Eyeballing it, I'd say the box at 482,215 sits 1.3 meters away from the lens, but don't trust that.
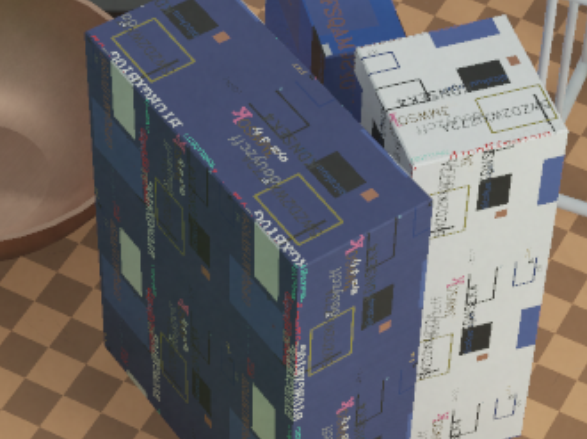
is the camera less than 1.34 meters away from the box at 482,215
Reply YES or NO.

YES.

